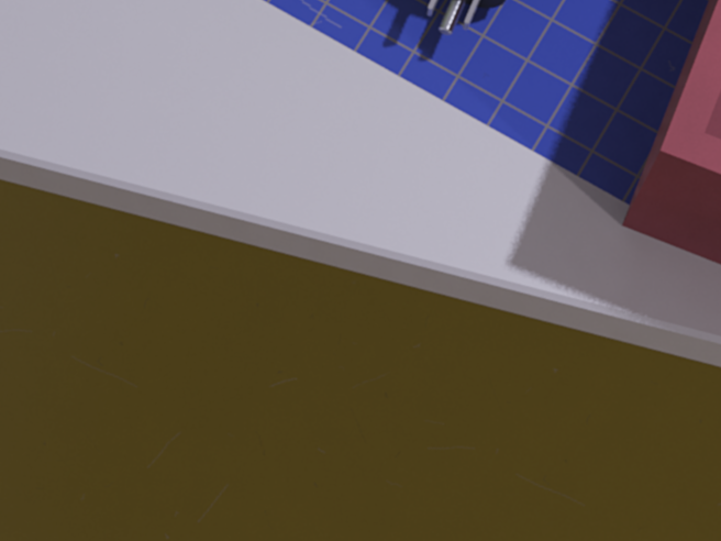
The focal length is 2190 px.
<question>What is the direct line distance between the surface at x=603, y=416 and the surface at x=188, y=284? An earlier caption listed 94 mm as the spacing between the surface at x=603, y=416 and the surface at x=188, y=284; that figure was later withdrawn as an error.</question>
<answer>approximately 270 mm</answer>
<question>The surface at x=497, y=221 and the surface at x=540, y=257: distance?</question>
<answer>approximately 18 mm</answer>
